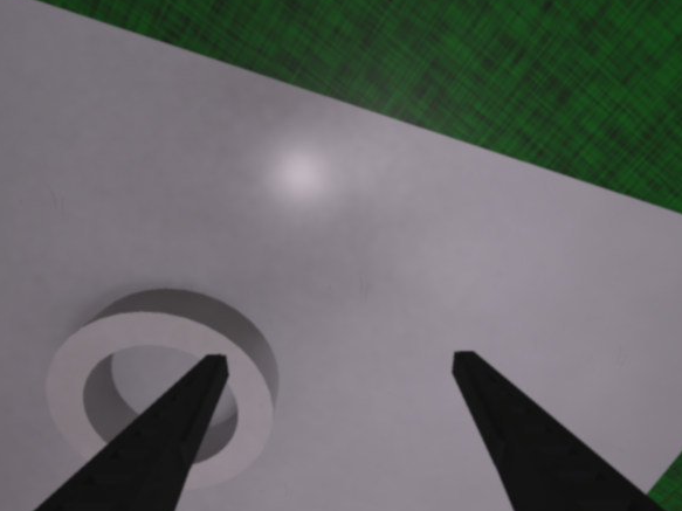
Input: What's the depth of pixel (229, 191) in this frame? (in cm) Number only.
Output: 16.1
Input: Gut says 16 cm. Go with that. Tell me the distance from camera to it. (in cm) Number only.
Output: 16.1
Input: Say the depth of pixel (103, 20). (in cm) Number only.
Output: 13.6
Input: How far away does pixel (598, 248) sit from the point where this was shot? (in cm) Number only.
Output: 17.8
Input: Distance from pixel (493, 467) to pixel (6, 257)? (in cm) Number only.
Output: 29.8
